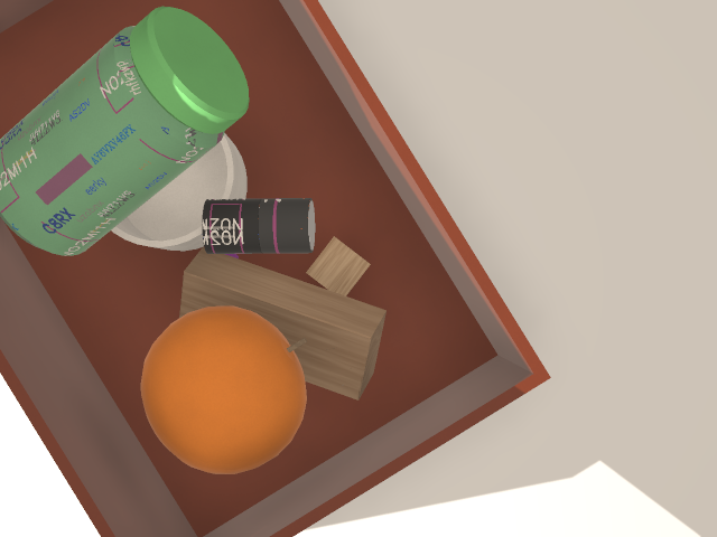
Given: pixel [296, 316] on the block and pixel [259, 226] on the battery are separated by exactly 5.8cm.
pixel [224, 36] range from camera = 64.5cm
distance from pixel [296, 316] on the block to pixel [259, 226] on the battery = 5.8cm
